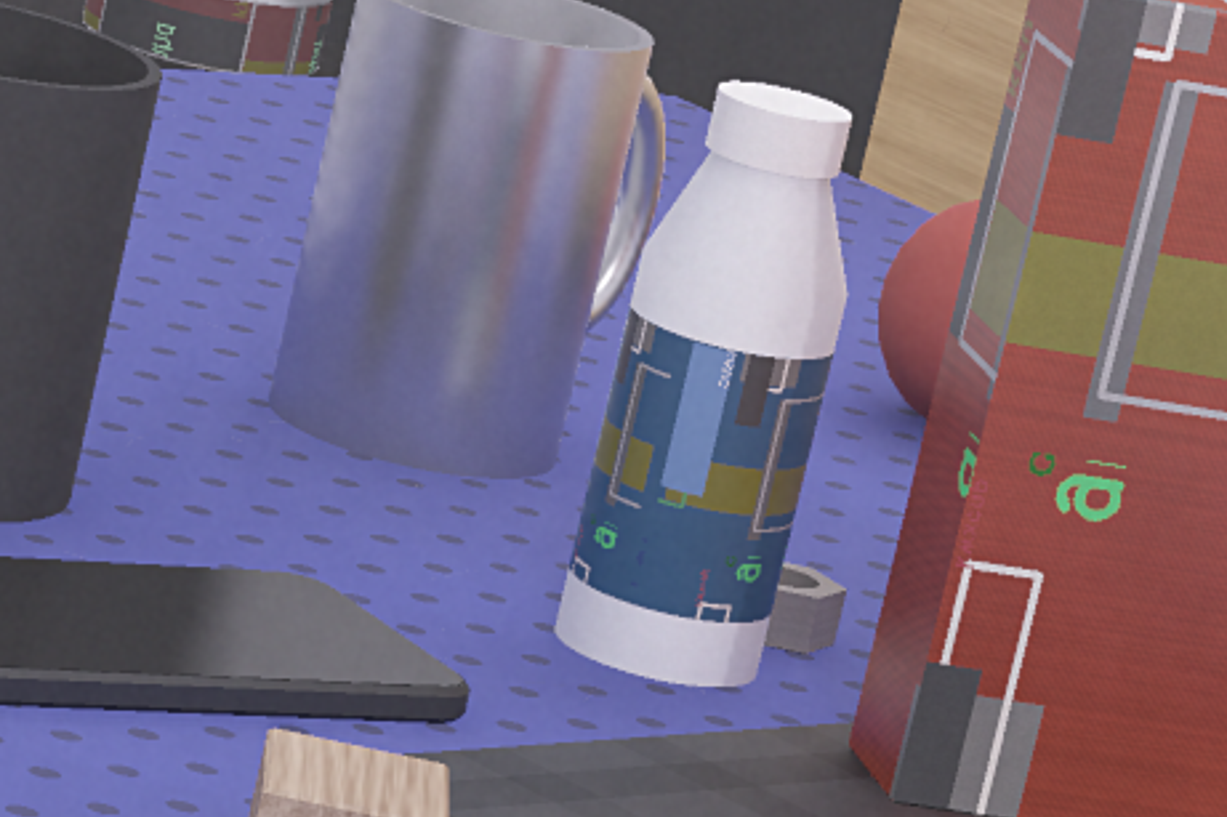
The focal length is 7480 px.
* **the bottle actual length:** 0.13 m
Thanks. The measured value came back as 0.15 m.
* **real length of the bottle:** 0.15 m
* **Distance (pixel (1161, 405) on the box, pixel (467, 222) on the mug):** 0.27 m
